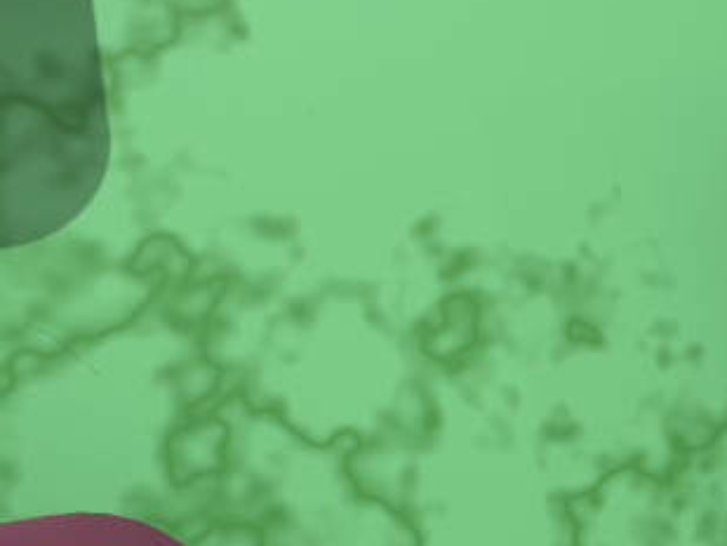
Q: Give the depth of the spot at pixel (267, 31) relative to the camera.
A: 6.4 inches.
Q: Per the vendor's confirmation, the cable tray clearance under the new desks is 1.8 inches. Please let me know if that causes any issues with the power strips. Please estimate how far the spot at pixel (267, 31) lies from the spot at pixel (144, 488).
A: The distance is about 3.4 inches.
